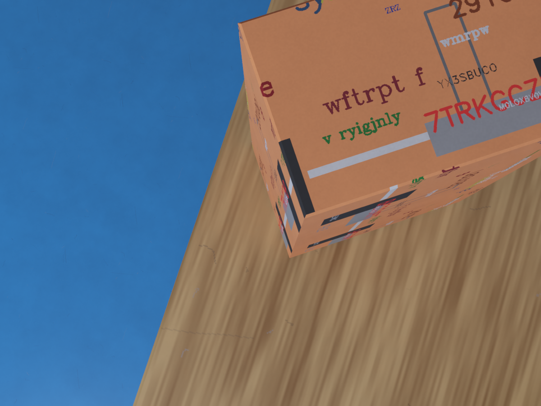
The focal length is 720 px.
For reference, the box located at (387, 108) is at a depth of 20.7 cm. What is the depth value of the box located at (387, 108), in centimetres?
20.7 cm

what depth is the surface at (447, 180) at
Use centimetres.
23.4 cm

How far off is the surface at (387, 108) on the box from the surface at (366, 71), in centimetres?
1.2 cm

